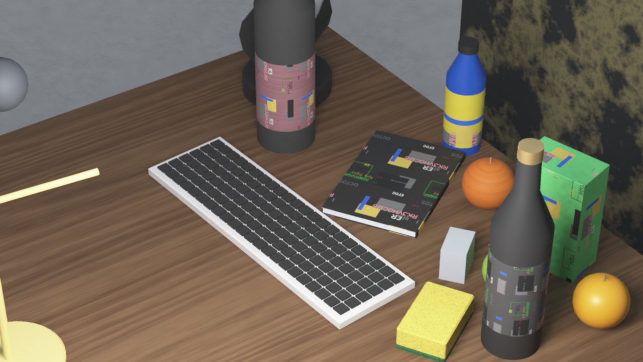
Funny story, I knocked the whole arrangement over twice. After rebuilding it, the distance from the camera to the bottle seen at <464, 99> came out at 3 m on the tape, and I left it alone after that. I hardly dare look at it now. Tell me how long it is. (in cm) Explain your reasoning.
Depth = 300.0 cm, as given
Opposite edges: (461, 150), (469, 36)
Span in pixels = √((469 − 461)² + (150 − 36)²) = 114 px
Focal length ≈ 1460 px
Physical span = depth × span in pixels ÷ focal length = 300.0 × 114 ÷ 1460 = 23.4 cm
